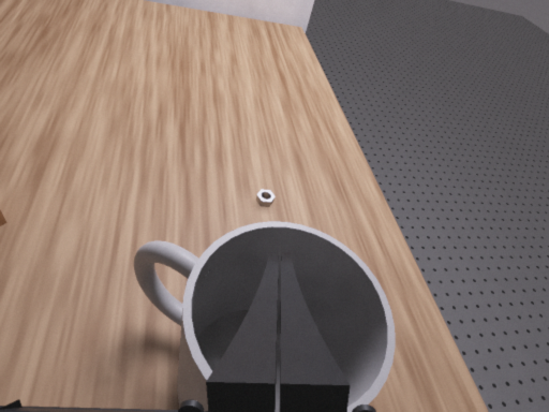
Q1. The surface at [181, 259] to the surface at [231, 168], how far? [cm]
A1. It comes to 16.8 cm.

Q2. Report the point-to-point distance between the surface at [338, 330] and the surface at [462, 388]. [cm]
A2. It comes to 10.5 cm.

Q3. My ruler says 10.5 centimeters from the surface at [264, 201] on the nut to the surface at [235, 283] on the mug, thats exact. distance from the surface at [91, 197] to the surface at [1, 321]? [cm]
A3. Straight line: 9.6 cm.

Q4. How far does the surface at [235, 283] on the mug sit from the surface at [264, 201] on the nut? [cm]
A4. It comes to 10.5 cm.

